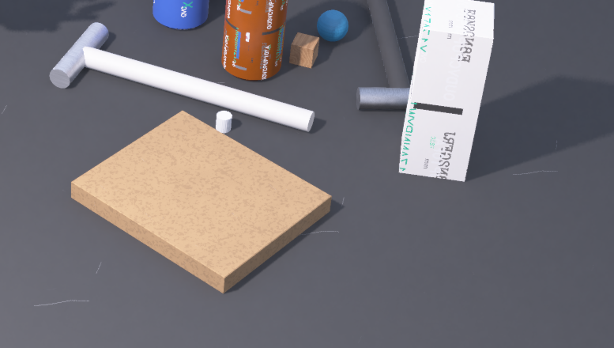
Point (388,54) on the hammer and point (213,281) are 46 centimetres apart.
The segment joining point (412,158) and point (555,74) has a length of 30 centimetres.
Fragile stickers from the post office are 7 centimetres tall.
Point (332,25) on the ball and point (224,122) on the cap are 23 centimetres apart.
